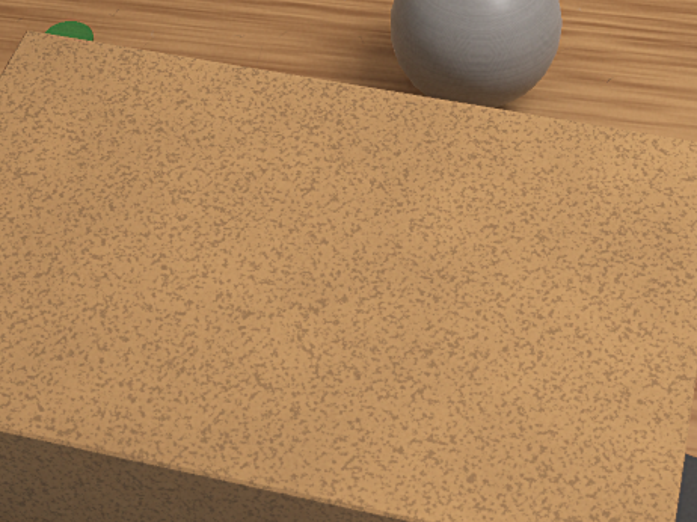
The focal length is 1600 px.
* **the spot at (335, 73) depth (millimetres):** 560
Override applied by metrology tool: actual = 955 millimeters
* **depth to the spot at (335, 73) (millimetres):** 955
